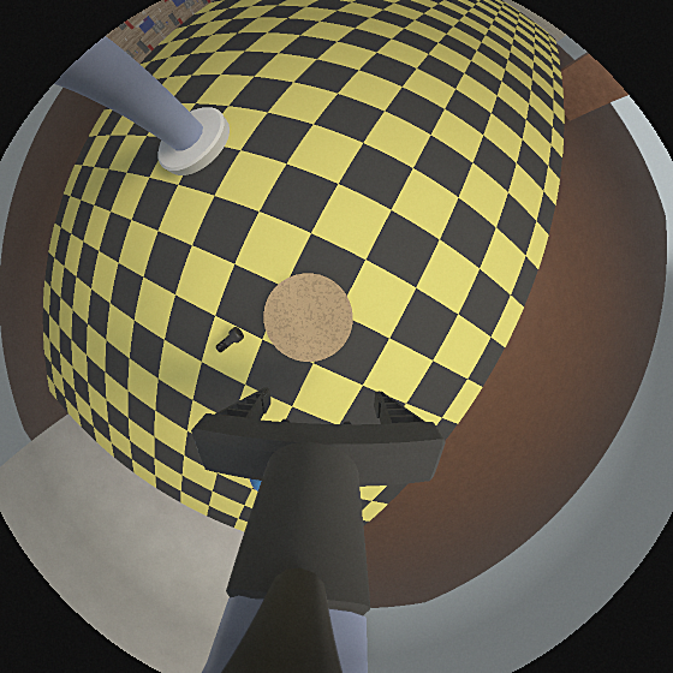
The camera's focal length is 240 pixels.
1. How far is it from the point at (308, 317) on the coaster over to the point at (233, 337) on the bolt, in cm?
7.7 cm
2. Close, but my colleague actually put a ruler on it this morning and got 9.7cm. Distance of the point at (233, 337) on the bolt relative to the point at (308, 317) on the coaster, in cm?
9.7 cm
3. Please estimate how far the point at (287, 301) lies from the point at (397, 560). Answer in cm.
331.8 cm
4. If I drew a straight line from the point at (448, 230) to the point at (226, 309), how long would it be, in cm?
31.2 cm
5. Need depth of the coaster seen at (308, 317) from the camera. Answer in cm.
28.7 cm
